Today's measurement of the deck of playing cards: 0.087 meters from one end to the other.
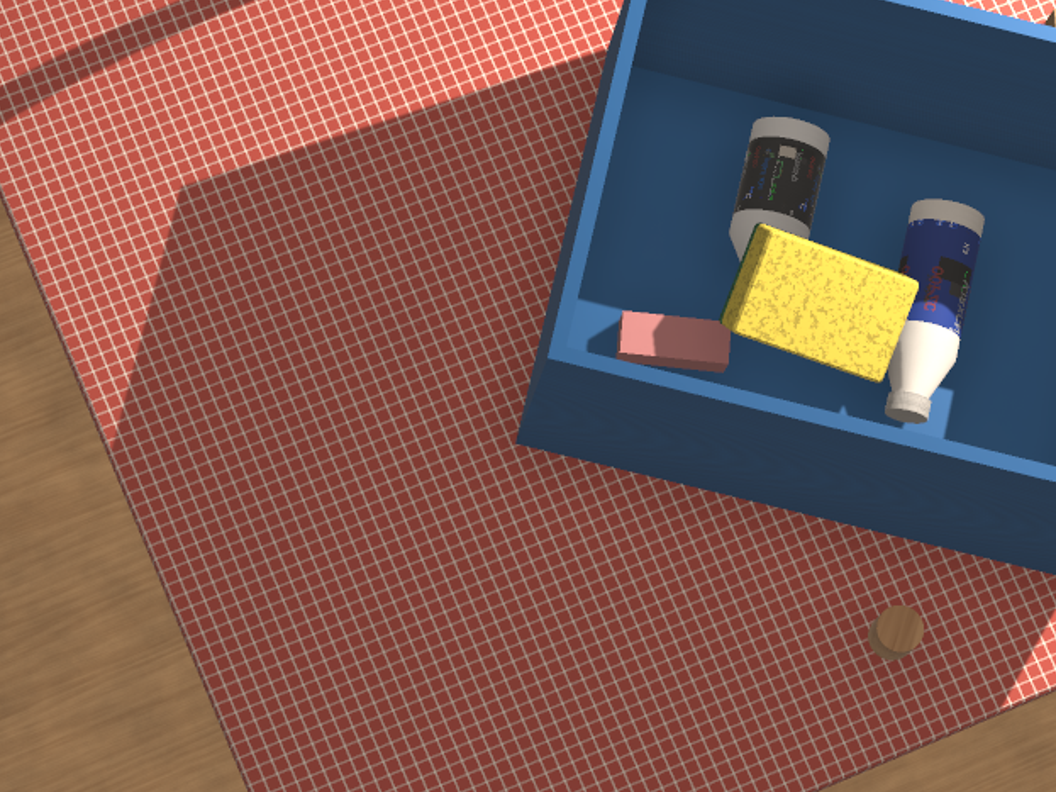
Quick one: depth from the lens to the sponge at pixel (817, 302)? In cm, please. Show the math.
Real size ~ 12.2 cm
Edge pixels: (737, 274), (899, 332)
Size in the image = sqrt((899 - 737)**2 + (332 - 274)**2) = 172 px
Focal length ~ 3390 px
Distance = focal length * real size / size in the image = 3390 * 12.2 / 172 = 240.5 cm
